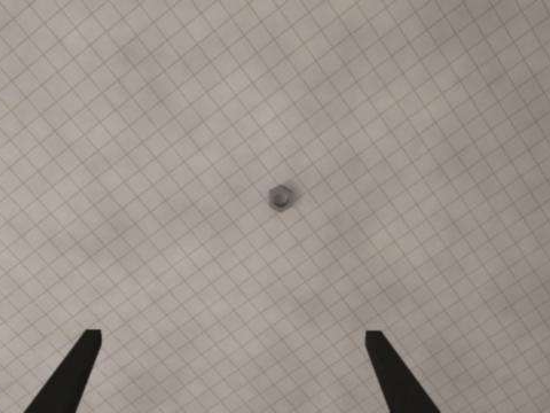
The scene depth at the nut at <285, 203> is 0.434 meters.
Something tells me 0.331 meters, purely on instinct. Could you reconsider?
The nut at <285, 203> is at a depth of 0.434 meters.
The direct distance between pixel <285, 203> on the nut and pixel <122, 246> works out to 0.12 meters.
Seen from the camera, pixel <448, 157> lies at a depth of 0.438 meters.
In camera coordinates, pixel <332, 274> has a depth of 0.458 meters.
